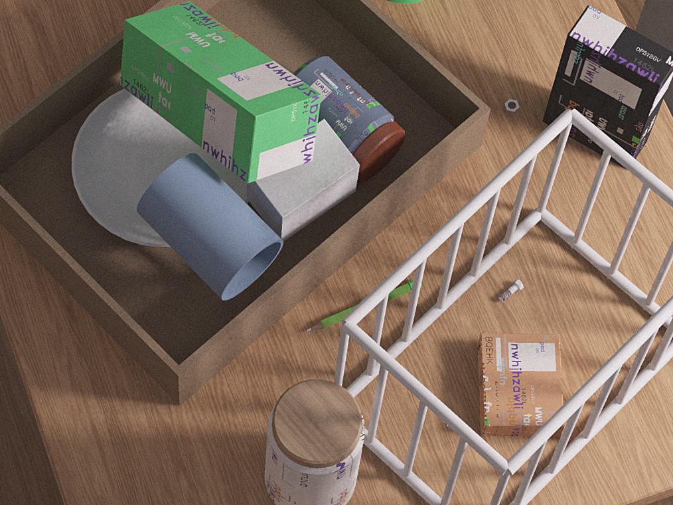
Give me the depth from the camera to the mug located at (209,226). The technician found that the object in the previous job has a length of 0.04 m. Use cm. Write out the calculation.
True span ≈ 13.5 cm
Edges: (159, 175), (258, 276)
Span in pixels = √((258 - 159)² + (276 - 175)²) = 141 px
Focal length ≈ 2180 px
Distance = focal length × true span / span in pixels = 2180 × 13.5 / 141 = 208.7 cm
